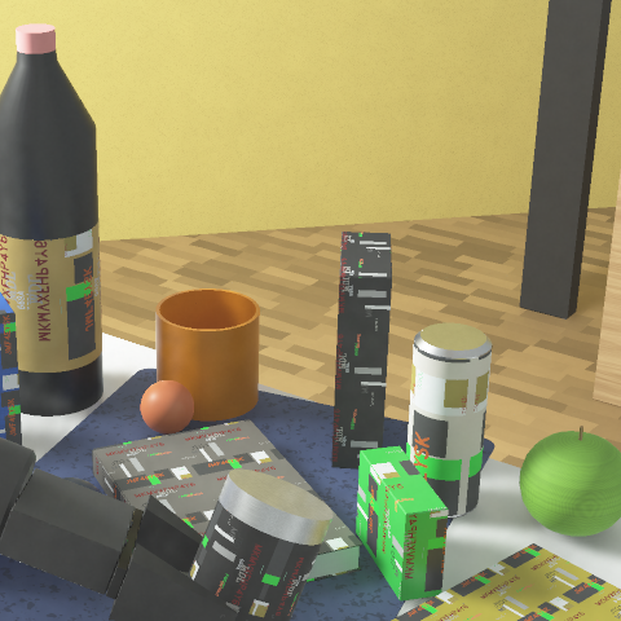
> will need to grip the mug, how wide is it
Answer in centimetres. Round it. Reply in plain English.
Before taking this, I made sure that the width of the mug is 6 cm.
6 cm wide.
